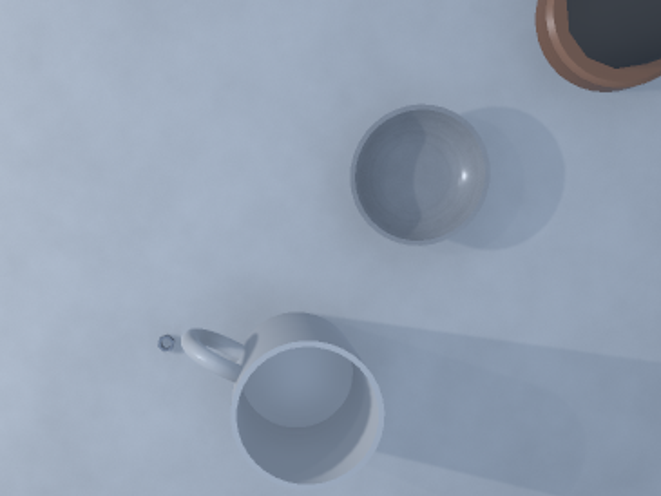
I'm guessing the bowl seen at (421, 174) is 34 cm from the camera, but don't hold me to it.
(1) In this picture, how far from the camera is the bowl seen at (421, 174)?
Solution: Approximately 47.9 cm.
